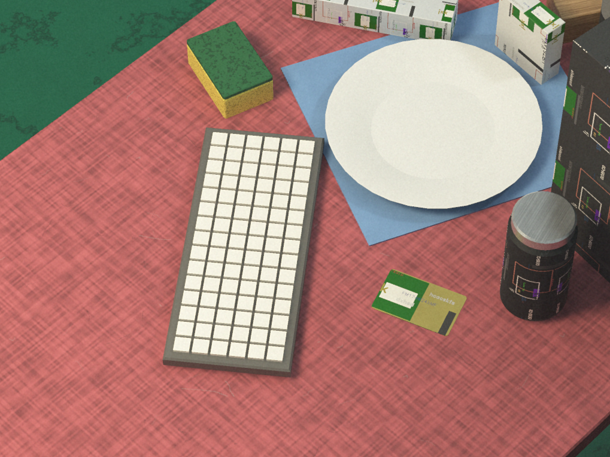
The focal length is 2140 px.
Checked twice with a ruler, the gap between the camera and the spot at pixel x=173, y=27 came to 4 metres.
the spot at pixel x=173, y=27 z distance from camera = 4 metres
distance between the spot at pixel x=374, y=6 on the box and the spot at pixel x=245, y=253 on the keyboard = 0.4 metres
